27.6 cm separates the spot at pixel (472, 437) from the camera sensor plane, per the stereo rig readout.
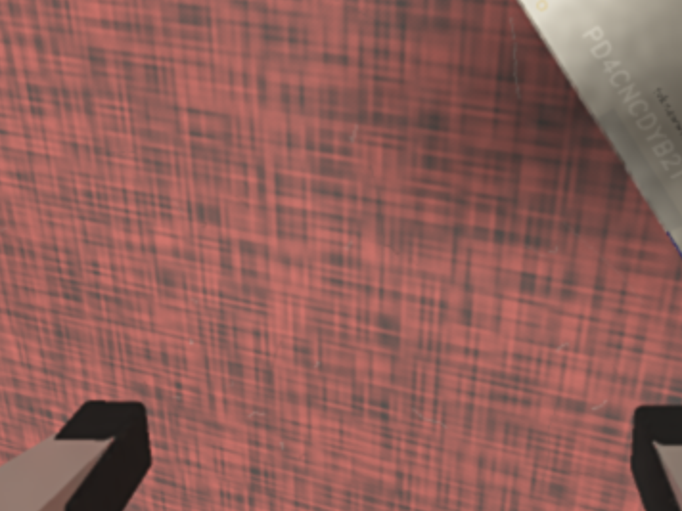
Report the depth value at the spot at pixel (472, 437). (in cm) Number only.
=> 27.6
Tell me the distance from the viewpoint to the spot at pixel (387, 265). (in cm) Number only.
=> 25.7
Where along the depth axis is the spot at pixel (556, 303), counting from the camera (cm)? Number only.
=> 23.8
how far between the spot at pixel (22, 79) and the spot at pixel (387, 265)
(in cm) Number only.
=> 14.3
